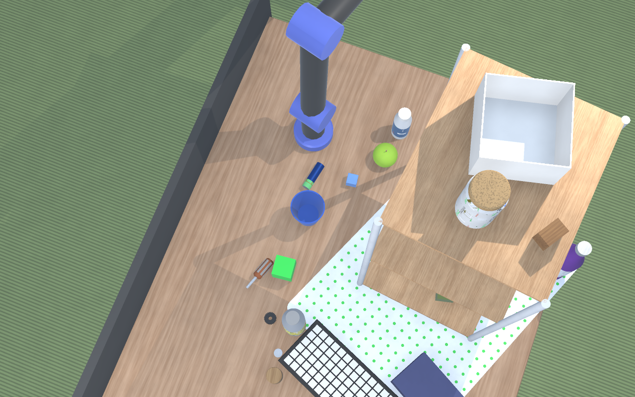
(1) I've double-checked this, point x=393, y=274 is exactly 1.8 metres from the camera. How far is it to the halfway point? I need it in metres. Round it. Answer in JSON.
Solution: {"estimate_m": 0.9}
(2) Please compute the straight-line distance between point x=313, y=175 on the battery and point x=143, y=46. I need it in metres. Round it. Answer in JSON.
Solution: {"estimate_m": 1.1}
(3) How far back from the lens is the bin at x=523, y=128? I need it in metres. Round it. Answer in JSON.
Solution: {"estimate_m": 1.2}
